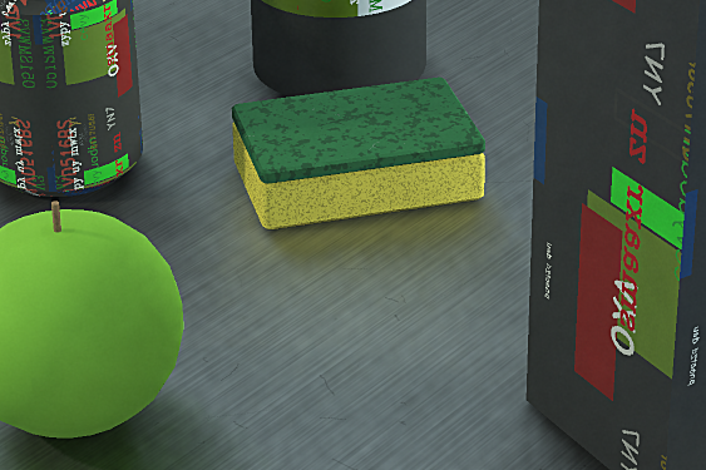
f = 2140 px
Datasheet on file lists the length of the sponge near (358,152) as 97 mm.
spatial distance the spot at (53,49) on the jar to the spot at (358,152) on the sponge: 121 mm.
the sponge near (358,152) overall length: 97 mm.
